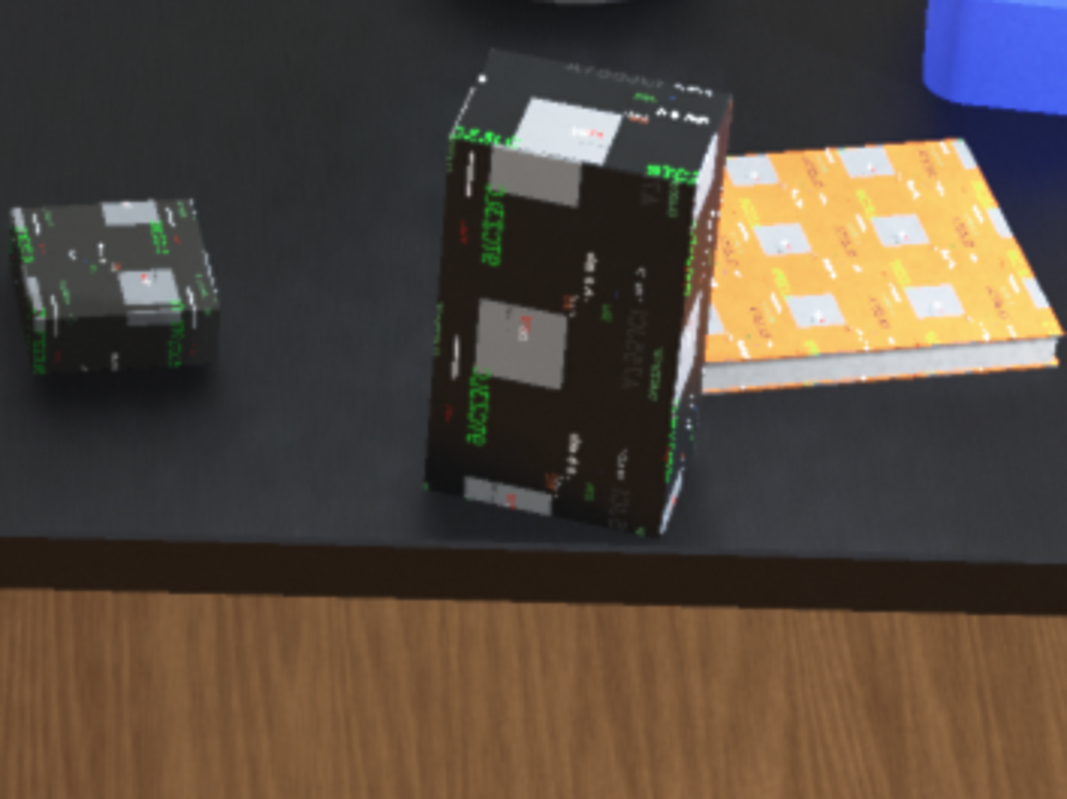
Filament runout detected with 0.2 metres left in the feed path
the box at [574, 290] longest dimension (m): 0.18
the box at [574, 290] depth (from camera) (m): 2.24
